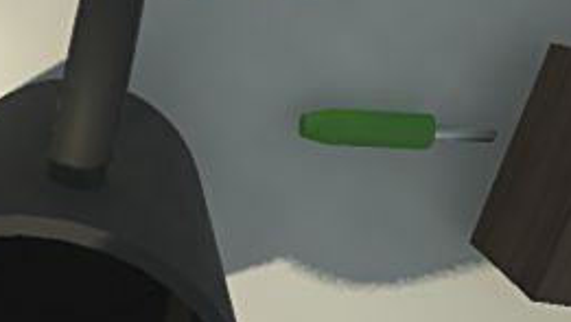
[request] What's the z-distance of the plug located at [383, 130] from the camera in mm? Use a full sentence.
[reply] Measured from the camera, the plug located at [383, 130] is 182 mm away.
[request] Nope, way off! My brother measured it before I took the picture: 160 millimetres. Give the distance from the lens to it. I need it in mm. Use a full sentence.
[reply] Seen from the camera, the plug located at [383, 130] lies at a depth of 160 mm.
